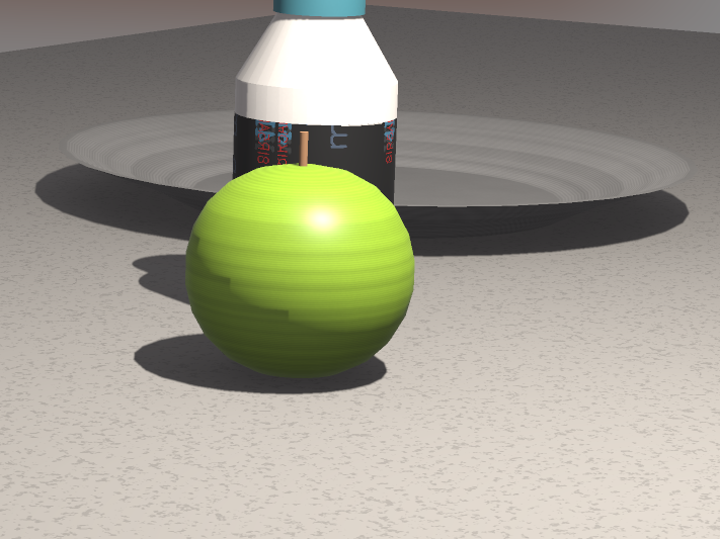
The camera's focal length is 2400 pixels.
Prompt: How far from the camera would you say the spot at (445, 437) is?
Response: Roughly 25.9 inches.

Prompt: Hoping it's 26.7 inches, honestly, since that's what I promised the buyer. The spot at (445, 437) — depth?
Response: Looks like 25.9 inches.

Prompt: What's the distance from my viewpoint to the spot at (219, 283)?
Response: Somewhere near 27.2 inches.

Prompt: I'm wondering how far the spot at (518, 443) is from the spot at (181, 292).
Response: approx 8.2 inches

